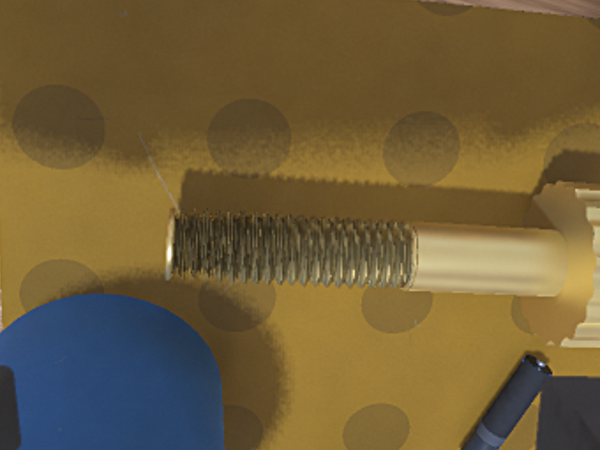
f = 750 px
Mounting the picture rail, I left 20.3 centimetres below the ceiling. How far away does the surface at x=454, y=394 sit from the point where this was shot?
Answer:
25.9 centimetres.
